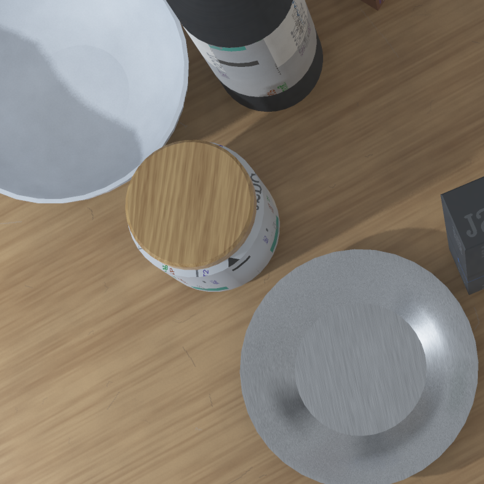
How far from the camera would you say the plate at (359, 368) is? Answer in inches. about 37.7 in
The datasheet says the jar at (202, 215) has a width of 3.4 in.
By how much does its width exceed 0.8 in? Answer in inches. 2.6 in
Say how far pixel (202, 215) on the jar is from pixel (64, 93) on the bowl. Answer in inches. about 7.2 in
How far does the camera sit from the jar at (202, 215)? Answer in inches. about 34.5 in
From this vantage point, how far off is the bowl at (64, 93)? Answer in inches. about 39 in
